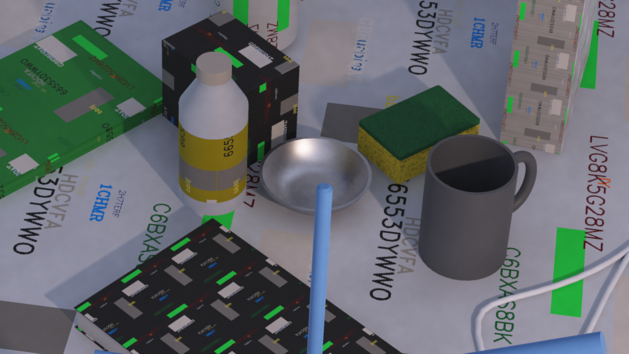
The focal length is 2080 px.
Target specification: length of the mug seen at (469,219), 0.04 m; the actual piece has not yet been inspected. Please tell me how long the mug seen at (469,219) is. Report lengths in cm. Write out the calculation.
Depth ≈ 176.6 cm
Opposite edges: (441, 275), (492, 138)
Size in pixels = √((492 − 441)² + (275 − 138)²) = 146 px
Real size = depth × size in pixels / focal length = 176.6 × 146 / 2080 = 12.4 cm
